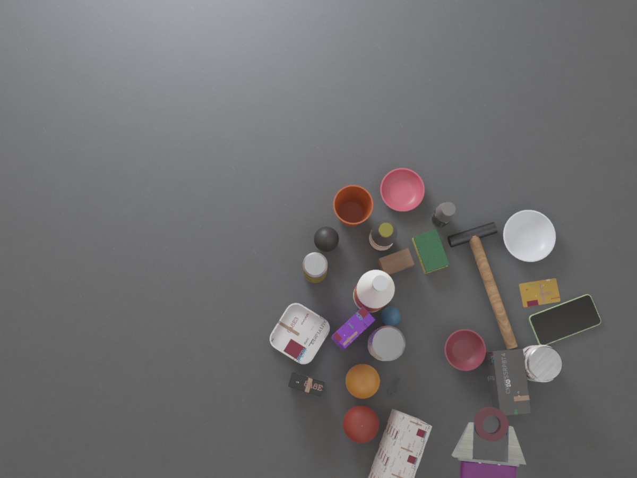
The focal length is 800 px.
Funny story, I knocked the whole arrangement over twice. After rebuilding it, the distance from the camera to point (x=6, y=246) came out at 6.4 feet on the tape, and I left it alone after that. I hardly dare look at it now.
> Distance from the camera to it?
6.4 feet
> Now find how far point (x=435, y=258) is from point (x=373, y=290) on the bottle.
around 1 foot
